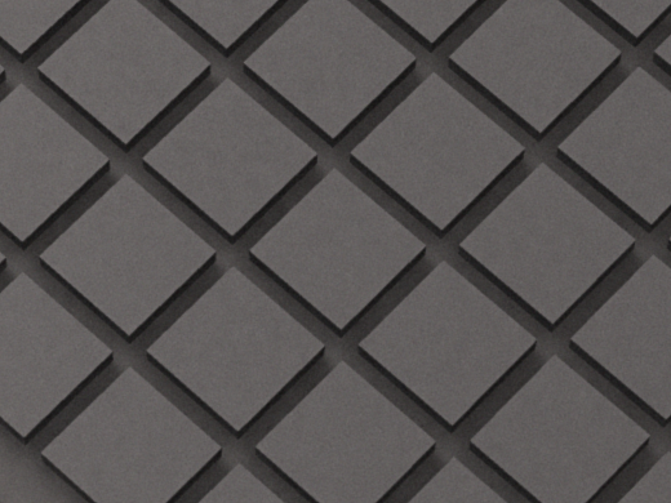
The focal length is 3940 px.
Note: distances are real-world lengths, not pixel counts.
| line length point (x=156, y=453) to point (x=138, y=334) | 1.8 centimetres |
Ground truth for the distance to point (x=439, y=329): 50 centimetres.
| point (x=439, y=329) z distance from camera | 50 centimetres |
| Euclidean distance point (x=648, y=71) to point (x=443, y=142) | 3 centimetres |
